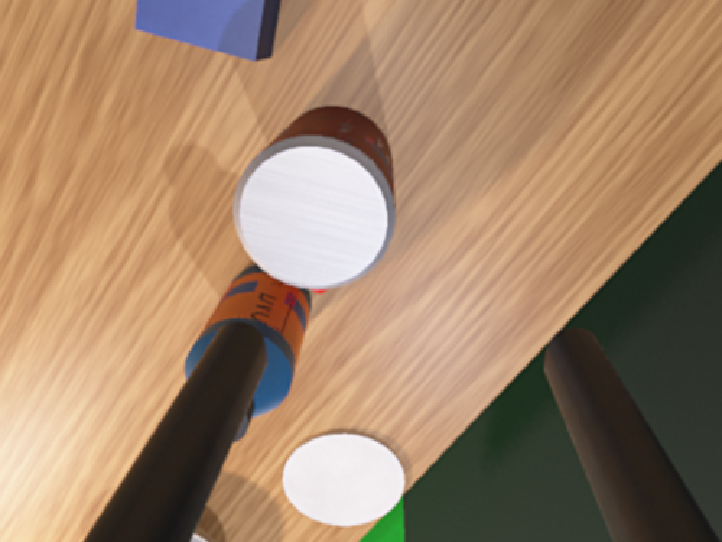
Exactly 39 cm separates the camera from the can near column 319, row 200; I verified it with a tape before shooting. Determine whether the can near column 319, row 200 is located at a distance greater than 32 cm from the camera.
yes

